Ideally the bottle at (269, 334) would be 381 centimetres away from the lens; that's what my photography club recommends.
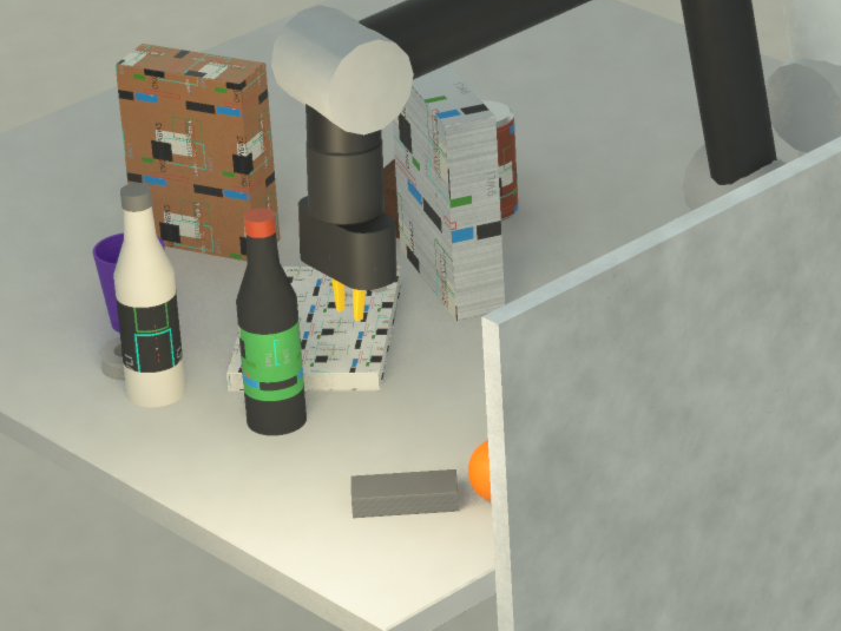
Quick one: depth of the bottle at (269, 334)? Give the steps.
Real size ≈ 5.7 cm
Endpoints: (239, 324), (297, 319)
Size in the image = √((297 - 239)² + (324 - 319)²) = 58 px
Focal length ≈ 3460 px
Distance = focal length · real size / size in the image = 3460 · 5.7 / 58 = 340.0 cm
